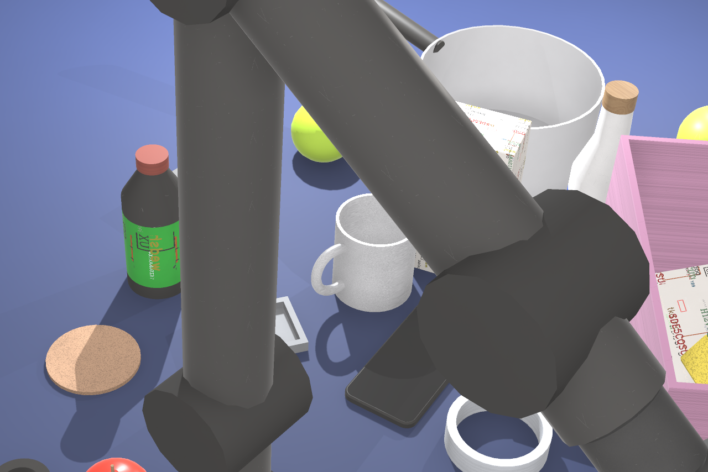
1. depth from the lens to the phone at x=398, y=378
118.6 centimetres
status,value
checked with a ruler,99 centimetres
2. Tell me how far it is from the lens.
99 centimetres
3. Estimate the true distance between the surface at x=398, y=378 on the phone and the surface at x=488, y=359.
45.5 centimetres
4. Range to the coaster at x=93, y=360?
99.2 centimetres
